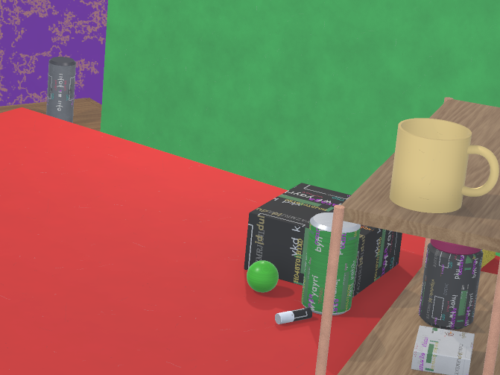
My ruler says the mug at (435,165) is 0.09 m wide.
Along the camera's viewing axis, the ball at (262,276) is 1.77 m out.
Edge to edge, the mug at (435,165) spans 0.09 m.
